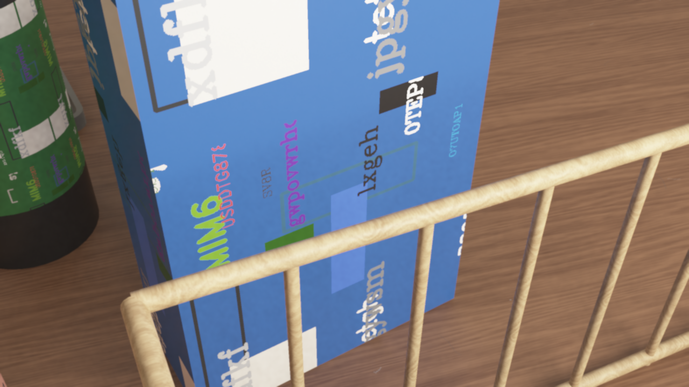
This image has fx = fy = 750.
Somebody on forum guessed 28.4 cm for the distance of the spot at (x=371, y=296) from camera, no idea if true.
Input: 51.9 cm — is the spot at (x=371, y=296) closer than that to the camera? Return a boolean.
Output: True
